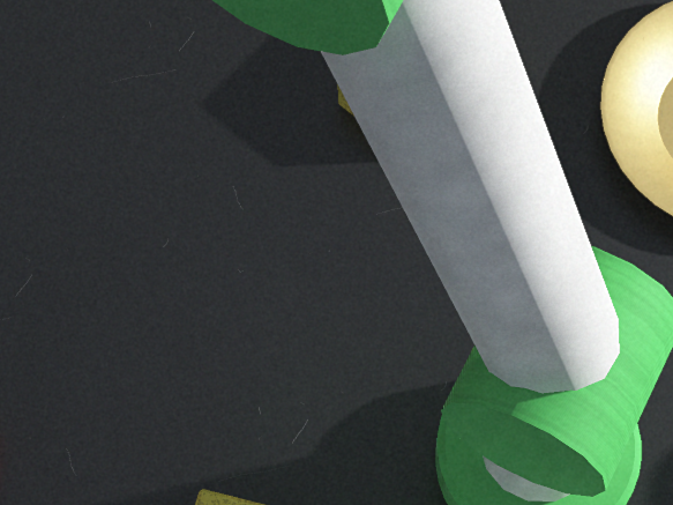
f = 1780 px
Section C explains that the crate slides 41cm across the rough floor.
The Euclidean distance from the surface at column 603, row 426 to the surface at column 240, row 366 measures 27.8cm.
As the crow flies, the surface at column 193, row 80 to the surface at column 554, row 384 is 38.8cm.
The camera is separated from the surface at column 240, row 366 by 101.7cm.
